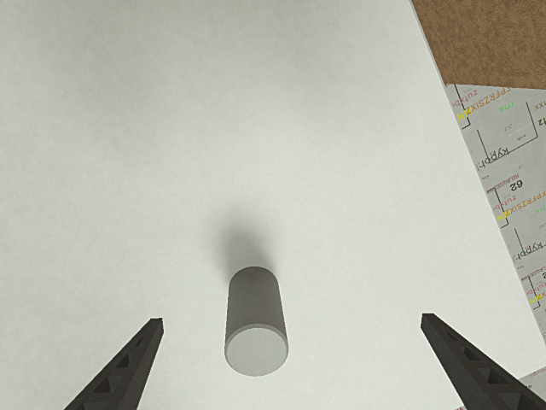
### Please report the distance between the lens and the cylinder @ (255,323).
I'd say 18 cm.

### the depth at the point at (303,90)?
That's 20.2 cm.

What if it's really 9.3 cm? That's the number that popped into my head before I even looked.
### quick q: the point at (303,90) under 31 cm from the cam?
yes

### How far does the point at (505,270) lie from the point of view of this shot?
Close to 24.9 cm.

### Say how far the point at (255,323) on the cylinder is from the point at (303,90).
Straight line: 12.2 cm.

